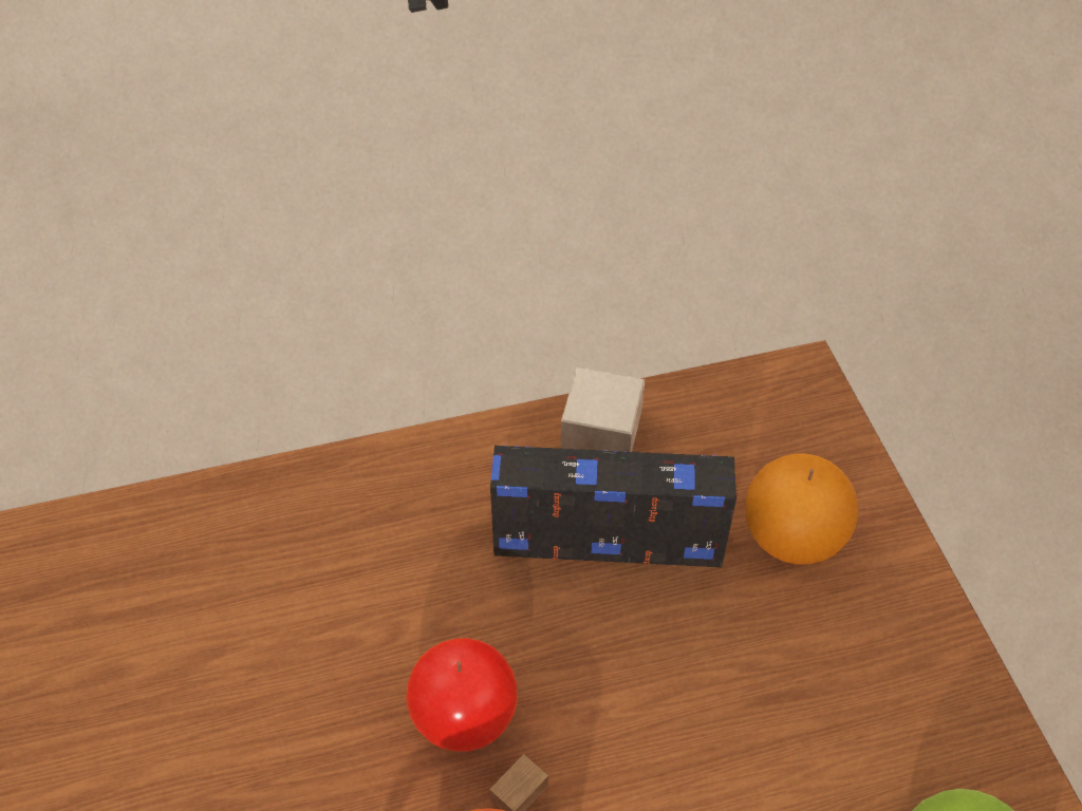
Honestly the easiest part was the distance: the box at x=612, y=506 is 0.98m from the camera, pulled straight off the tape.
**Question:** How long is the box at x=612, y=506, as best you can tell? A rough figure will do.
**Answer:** 0.19m end to end.

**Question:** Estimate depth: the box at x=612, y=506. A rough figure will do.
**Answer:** It's 0.98m.

